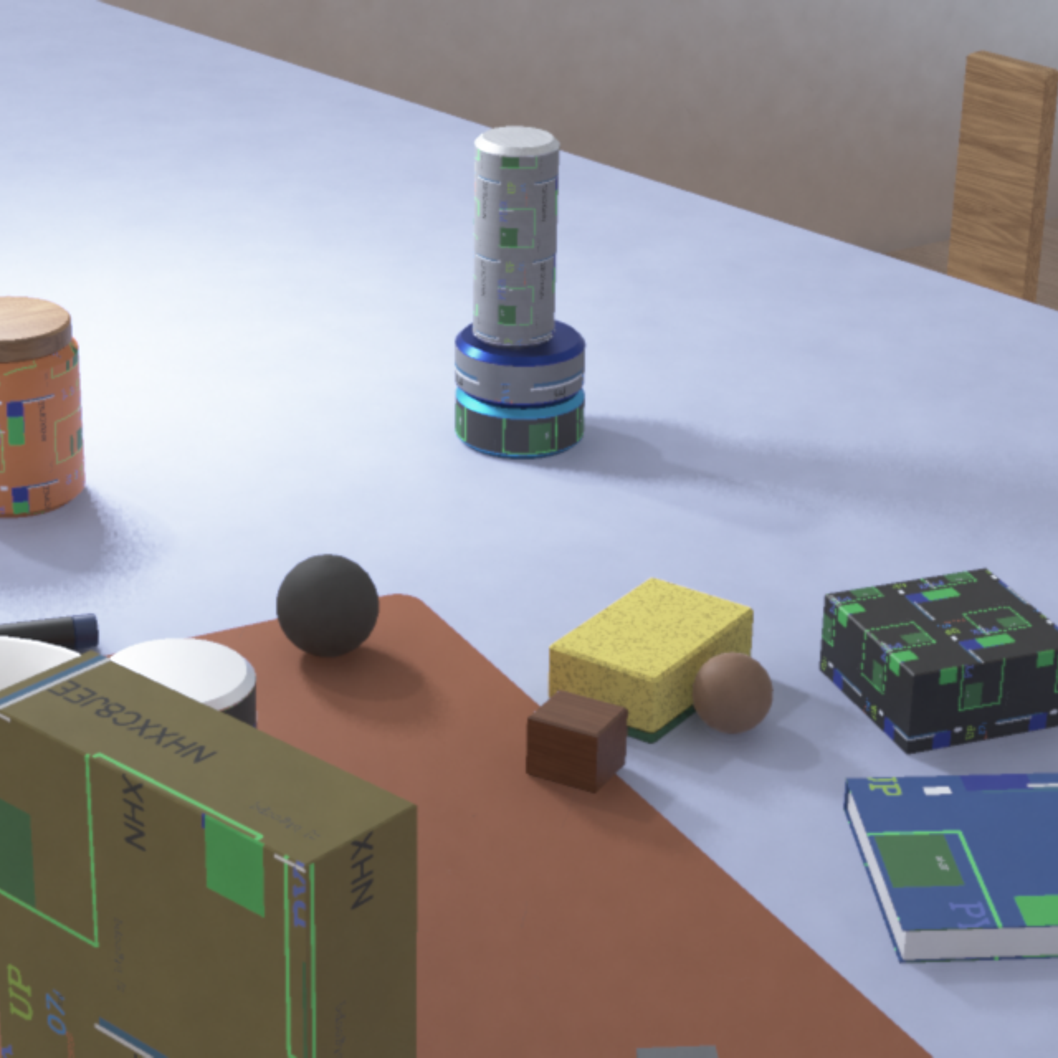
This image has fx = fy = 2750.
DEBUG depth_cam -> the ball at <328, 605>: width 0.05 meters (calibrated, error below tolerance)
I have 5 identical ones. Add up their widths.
0.25 meters
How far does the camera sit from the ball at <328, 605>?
Approximately 1.36 meters
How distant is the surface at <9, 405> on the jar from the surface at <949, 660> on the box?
Approximately 0.54 meters
